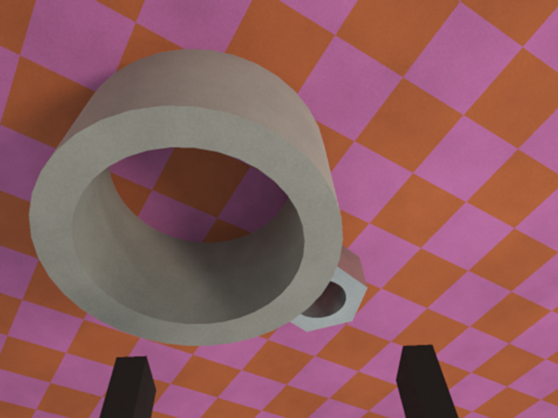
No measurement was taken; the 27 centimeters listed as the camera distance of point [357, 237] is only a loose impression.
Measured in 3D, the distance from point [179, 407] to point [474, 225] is 20.5 centimeters.
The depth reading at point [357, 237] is 22.4 centimeters.
